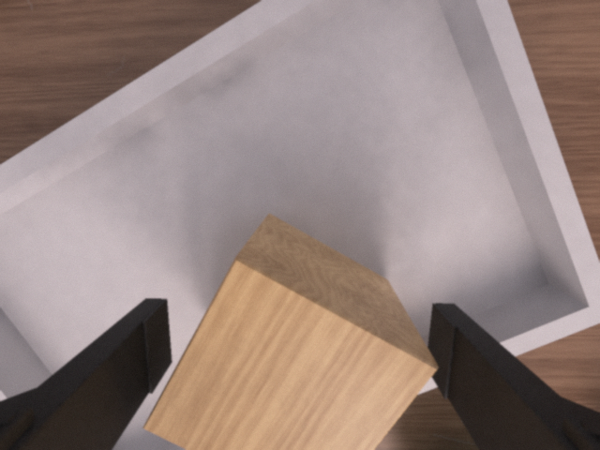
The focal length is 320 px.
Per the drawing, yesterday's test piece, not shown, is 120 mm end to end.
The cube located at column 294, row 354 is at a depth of 77 mm.
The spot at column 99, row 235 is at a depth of 131 mm.
